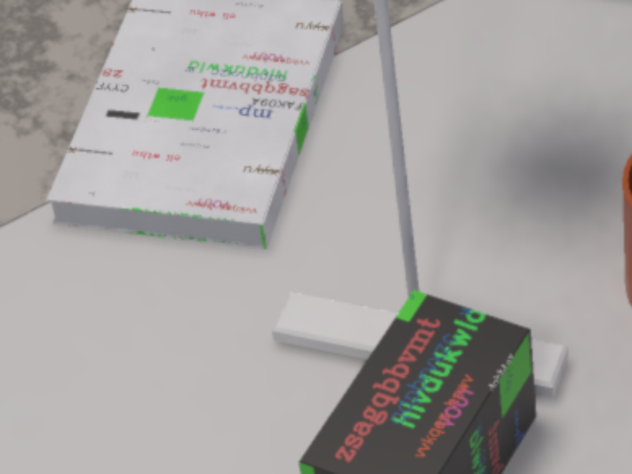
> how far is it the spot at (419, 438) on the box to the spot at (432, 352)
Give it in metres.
0.06 m
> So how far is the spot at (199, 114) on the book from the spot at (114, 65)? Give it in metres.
0.07 m
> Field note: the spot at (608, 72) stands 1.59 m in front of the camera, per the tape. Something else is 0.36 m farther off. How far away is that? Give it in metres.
1.95 m
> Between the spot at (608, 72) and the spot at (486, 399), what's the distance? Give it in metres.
0.33 m
